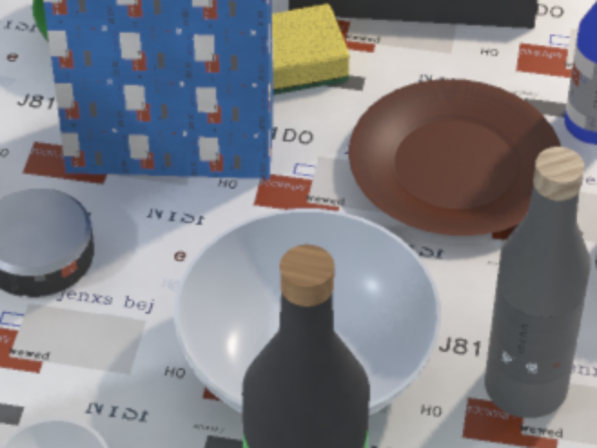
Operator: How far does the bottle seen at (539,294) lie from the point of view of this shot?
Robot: 122.6 cm
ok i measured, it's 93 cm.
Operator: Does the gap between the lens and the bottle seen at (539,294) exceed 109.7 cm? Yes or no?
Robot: no
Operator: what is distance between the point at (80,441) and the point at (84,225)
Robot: 13.4 cm
